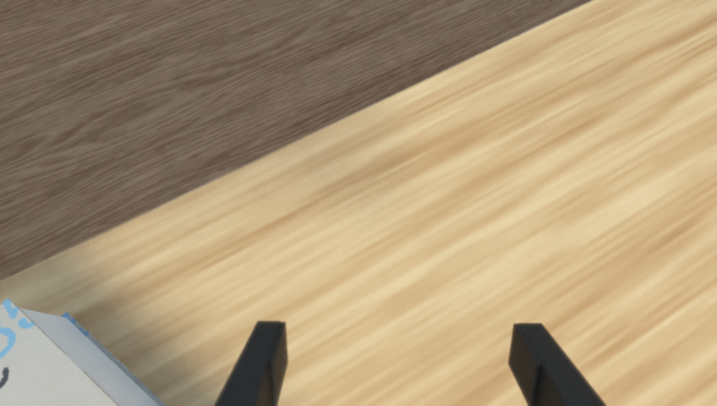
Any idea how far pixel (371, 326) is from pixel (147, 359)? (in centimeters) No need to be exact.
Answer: ~9 centimetres
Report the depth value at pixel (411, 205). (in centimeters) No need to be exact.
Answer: Looks like 19 centimetres.
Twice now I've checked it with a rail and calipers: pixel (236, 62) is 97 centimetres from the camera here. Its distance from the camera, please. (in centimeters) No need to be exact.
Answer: According to the information above, 97 centimetres.
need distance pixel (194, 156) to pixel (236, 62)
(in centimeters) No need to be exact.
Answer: 25 centimetres
